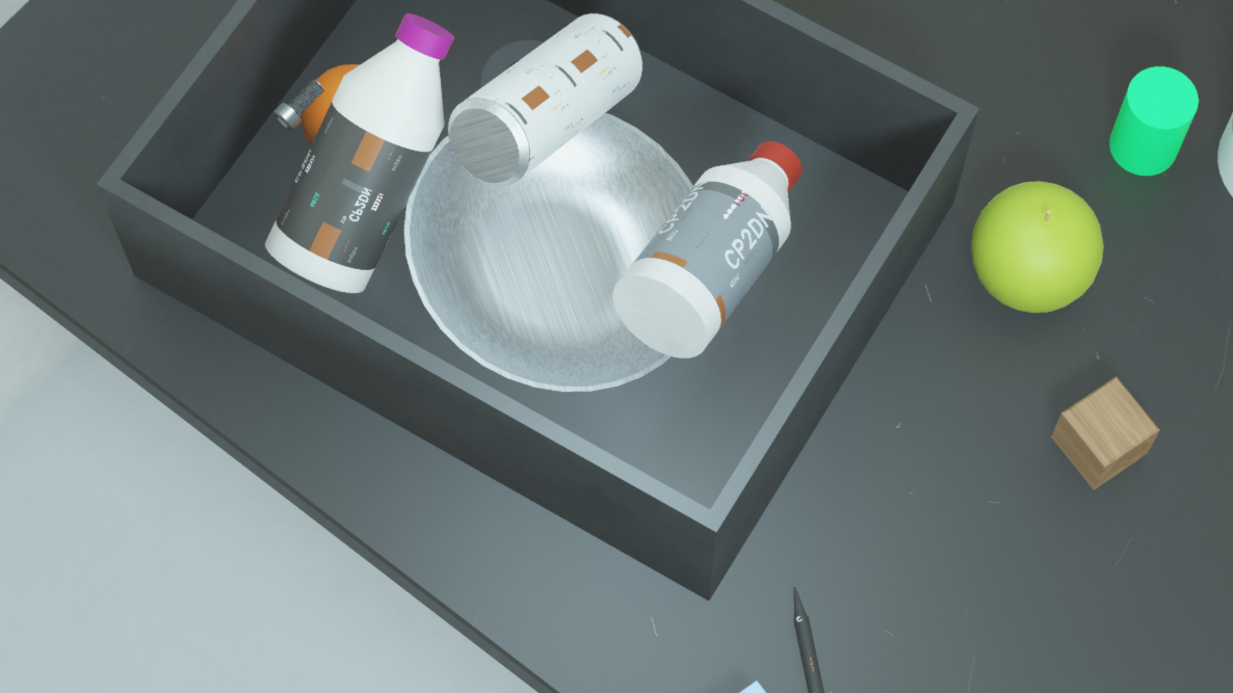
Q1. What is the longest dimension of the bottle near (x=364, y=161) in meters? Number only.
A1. 0.16

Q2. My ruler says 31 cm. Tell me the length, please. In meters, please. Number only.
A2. 0.31

